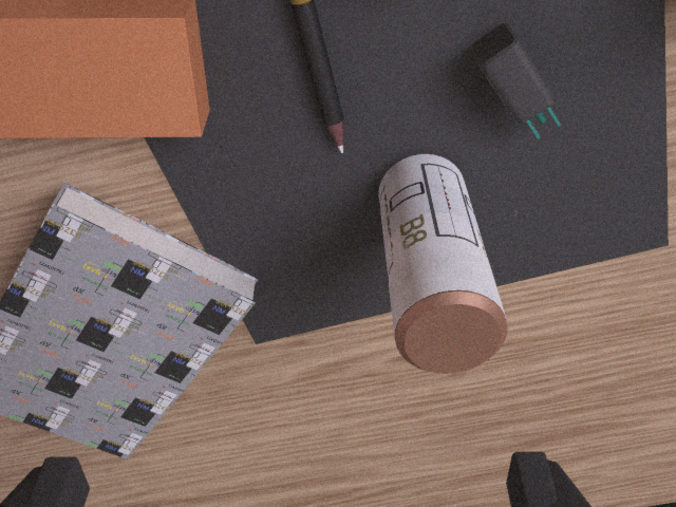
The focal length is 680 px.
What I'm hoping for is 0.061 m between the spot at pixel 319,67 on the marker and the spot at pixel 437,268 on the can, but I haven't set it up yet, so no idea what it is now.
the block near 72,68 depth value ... 0.341 m
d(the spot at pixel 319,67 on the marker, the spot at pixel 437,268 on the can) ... 0.128 m
